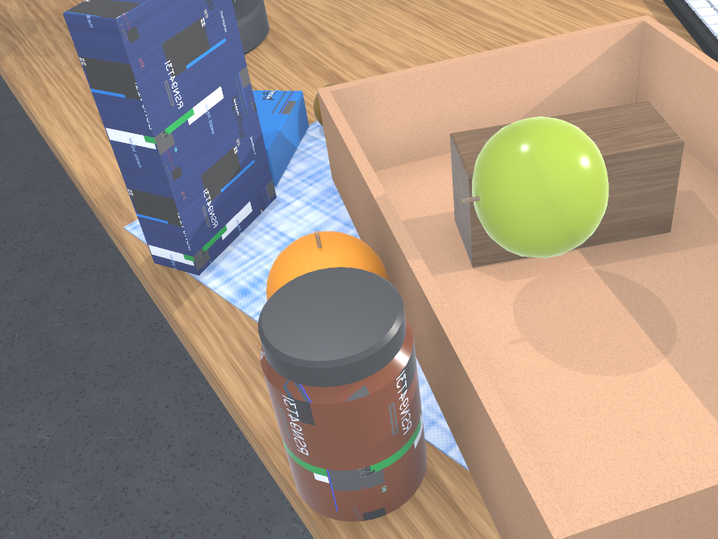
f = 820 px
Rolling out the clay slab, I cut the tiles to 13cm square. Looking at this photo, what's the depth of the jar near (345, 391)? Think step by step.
Real size ≈ 6.4 cm
Endpoints: (275, 414), (417, 373)
Size in the image = √((417 - 275)² + (414 - 373)²) = 148 px
Distance from the camera = focal length × real size / size in the image = 820 × 6.4 / 148 = 35.5 cm
